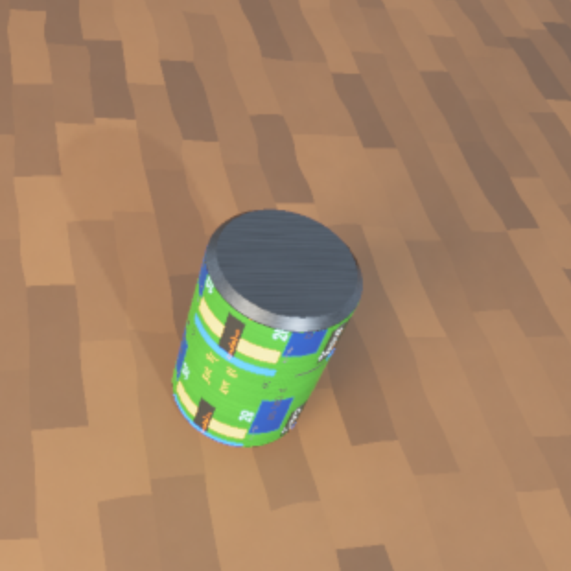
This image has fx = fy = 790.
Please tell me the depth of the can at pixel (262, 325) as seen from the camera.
341 mm
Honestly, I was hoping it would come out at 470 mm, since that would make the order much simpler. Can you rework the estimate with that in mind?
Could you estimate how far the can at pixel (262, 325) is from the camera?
341 mm
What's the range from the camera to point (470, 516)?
429 mm
